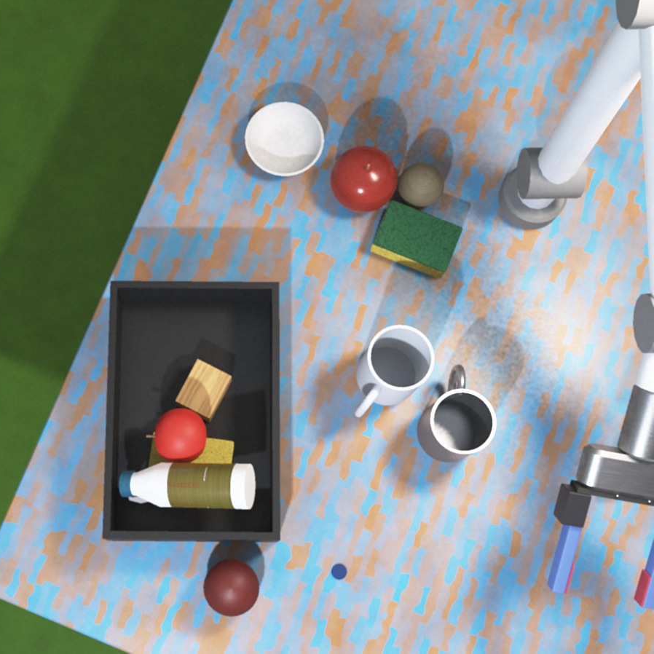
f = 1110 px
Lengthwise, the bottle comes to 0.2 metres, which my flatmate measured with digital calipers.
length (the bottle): 0.2 metres
